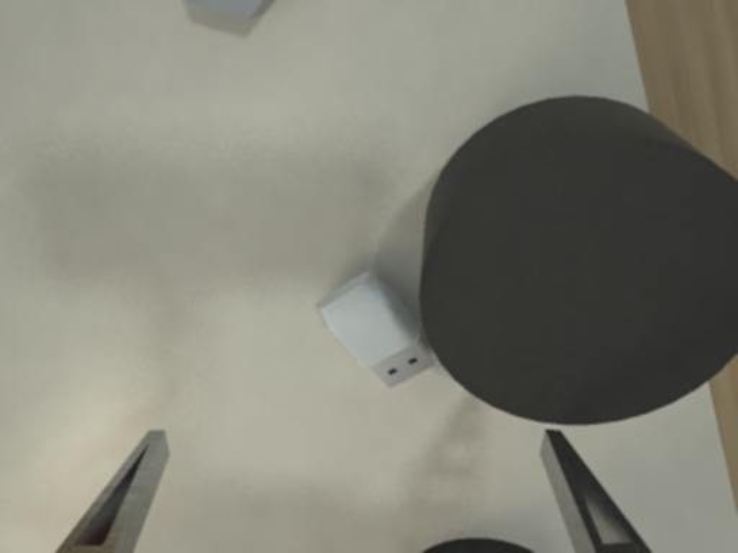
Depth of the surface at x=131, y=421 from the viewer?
The camera is 17cm from the surface at x=131, y=421.

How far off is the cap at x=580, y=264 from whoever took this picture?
About 9.8cm from the camera.

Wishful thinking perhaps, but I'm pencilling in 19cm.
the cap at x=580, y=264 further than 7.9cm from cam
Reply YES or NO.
YES

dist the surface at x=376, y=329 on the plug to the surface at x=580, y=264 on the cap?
Roughly 5.3cm.

